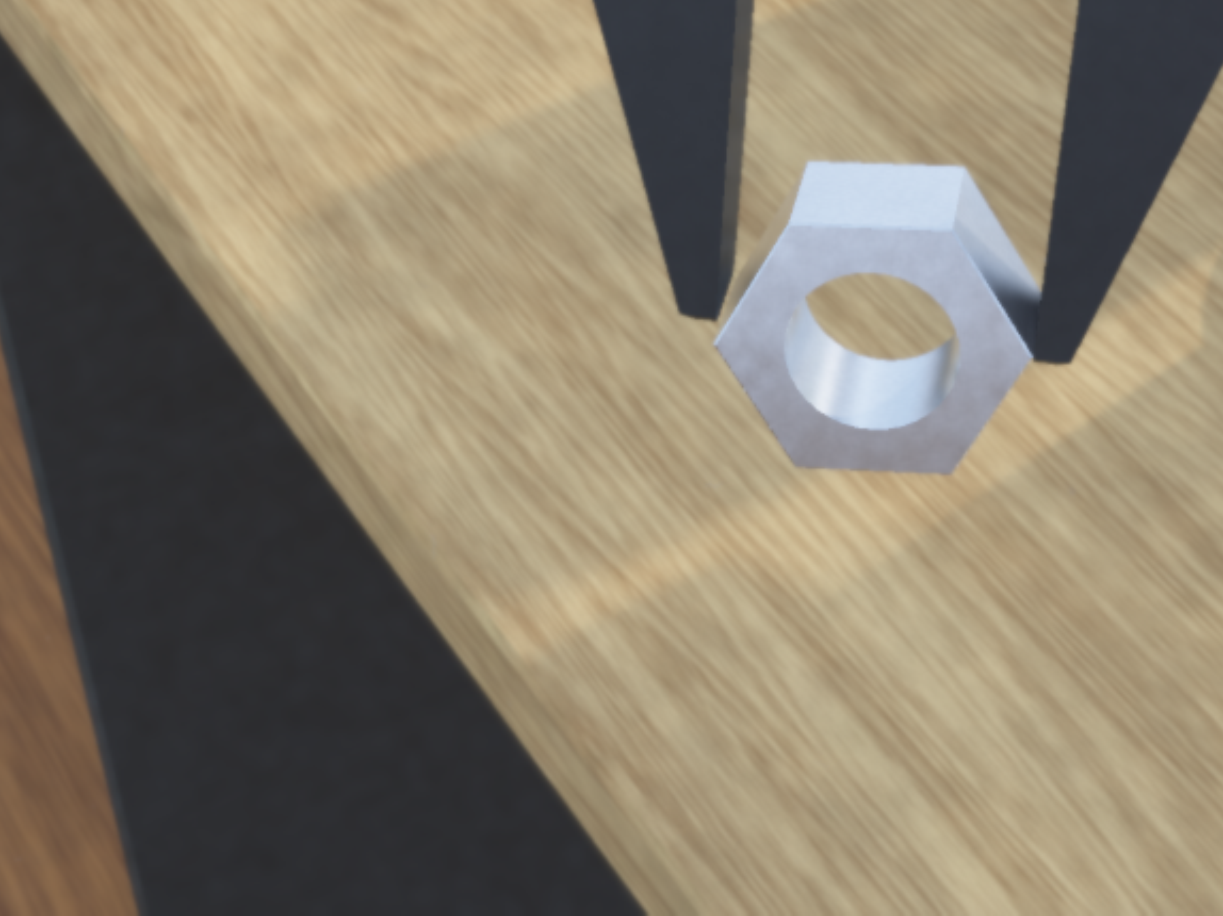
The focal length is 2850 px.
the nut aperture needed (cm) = 3.6
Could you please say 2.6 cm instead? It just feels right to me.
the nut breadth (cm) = 3.6
